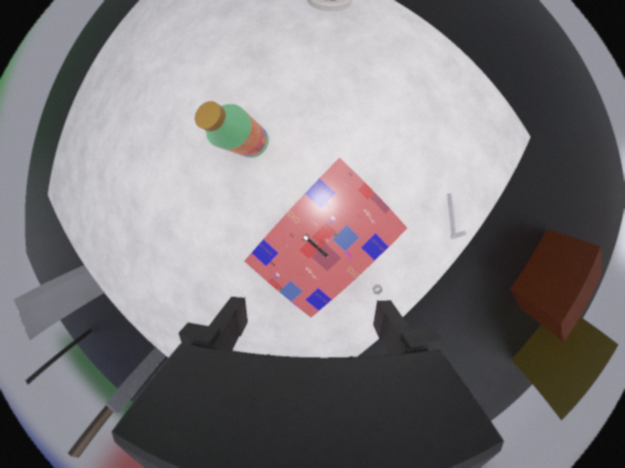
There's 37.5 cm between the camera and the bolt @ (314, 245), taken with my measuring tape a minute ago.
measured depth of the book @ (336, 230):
37.7 cm
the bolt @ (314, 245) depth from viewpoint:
37.5 cm
